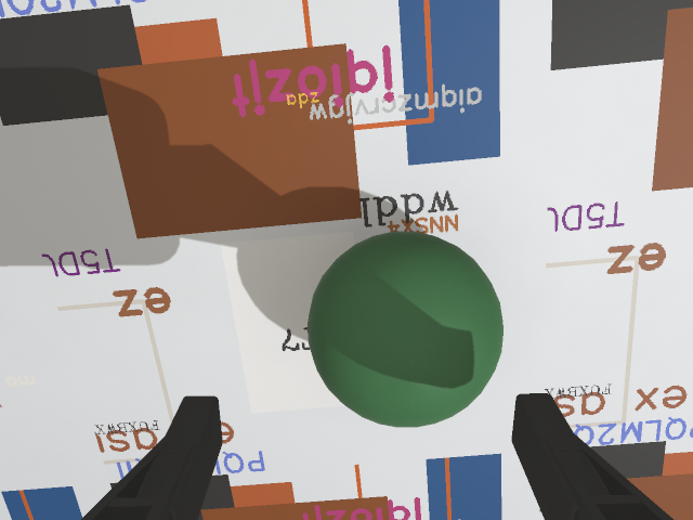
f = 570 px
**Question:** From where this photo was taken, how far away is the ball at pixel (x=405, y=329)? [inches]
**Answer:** 5.5 inches

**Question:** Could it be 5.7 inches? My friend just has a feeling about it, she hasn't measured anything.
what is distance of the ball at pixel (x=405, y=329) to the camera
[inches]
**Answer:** 5.5 inches

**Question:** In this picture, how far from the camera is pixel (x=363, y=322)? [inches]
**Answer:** 5.6 inches

